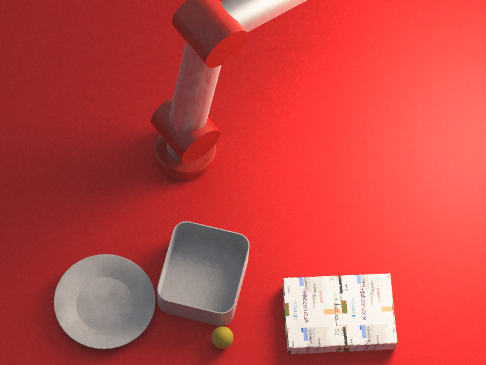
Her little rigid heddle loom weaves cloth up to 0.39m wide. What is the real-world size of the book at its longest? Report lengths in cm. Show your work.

Distance ≈ 341.1 cm
Opposite edges: (284, 316), (393, 311)
Size in pixels = √((393 − 284)² + (316 − 311)²) = 109 px
Focal length ≈ 1750 px
Actual size = distance × size in pixels ÷ focal length = 341.1 × 109 ÷ 1750 = 21.2 cm
